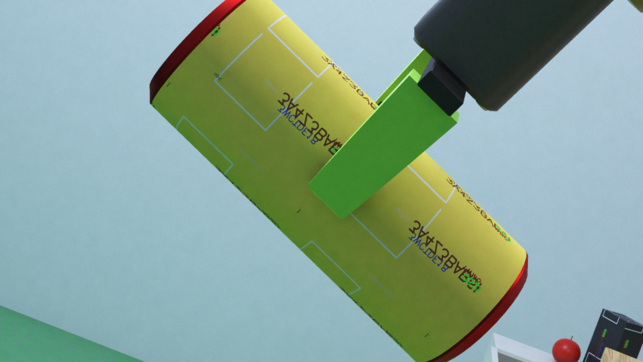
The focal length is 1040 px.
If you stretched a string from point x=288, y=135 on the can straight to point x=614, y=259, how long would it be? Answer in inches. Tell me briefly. Just about 125.1 inches.
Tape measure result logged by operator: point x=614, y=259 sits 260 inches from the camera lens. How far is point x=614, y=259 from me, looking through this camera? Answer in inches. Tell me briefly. 260 inches, as you mentioned.
